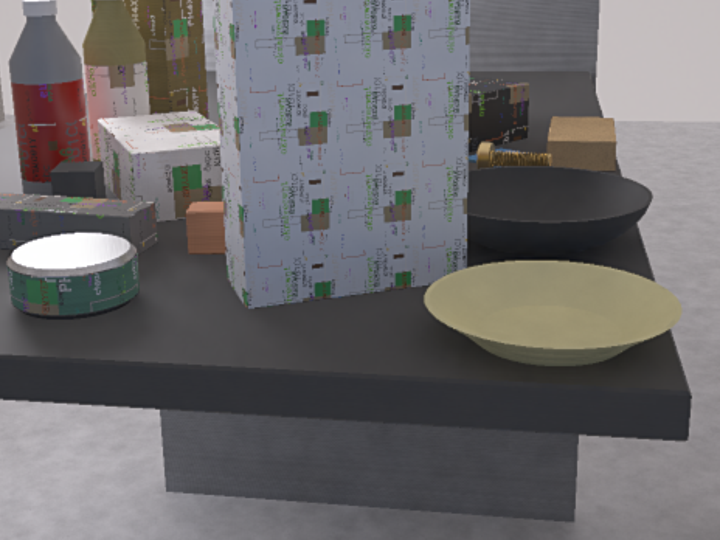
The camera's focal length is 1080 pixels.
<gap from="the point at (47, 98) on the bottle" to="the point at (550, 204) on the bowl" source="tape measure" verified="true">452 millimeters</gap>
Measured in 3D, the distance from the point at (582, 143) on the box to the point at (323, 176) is 426 millimeters.
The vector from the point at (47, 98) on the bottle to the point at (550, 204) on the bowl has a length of 452 millimeters.
